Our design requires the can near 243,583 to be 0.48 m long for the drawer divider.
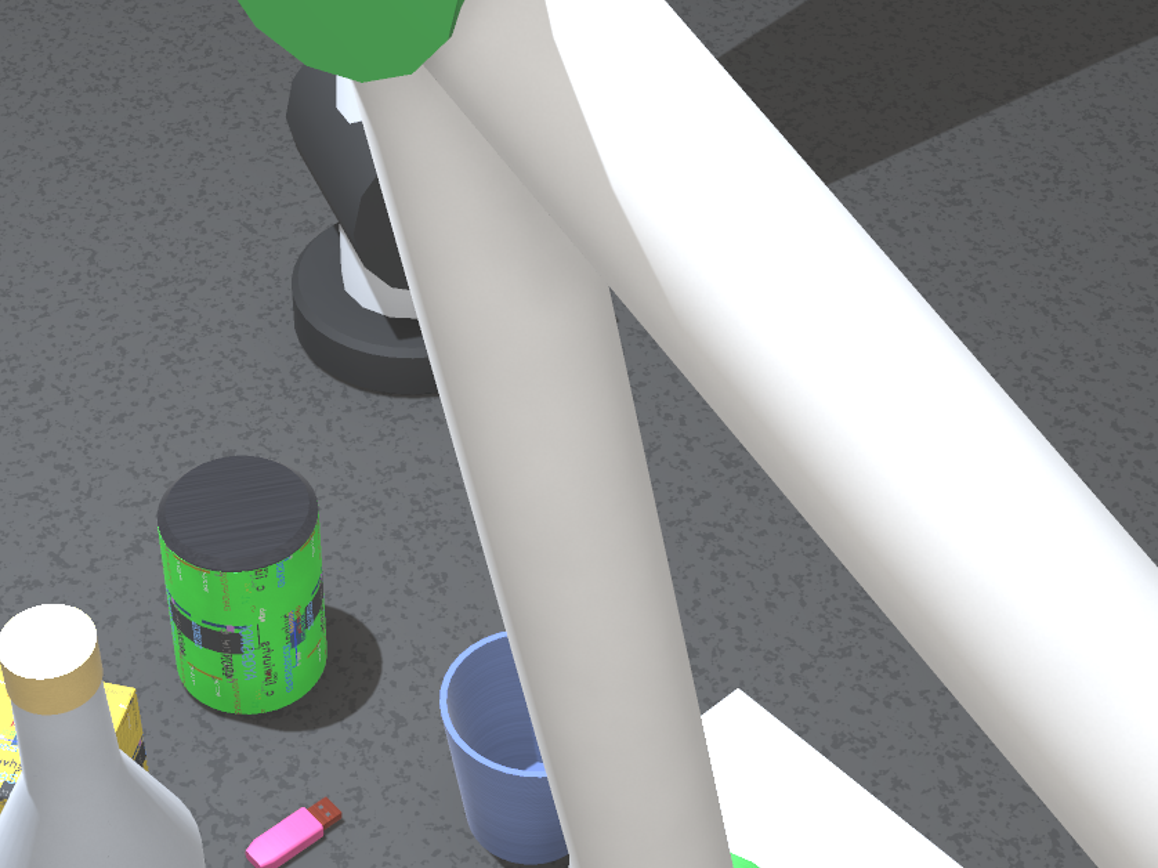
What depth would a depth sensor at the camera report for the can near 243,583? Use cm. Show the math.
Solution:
Real size ≈ 12.6 cm
Opposite edges: (234, 456), (251, 715)
Size in the image = √((251 - 234)² + (715 - 456)²) = 260 px
Focal length ≈ 2010 px
Depth = focal length · real size / size in the image = 2010 · 12.6 / 260 = 97.4 cm
